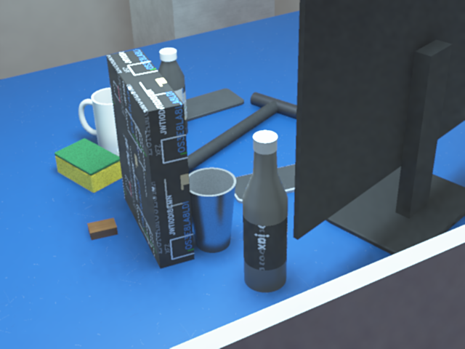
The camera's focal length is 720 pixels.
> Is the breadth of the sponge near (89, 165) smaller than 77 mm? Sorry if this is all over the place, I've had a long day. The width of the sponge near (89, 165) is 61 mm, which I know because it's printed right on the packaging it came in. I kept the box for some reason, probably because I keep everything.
Yes
